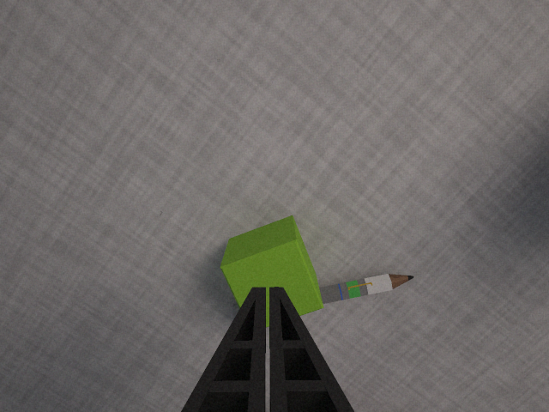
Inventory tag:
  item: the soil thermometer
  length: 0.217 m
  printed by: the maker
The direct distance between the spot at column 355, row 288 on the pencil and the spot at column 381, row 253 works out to 0.025 m.
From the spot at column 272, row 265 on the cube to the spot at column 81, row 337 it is 0.138 m.
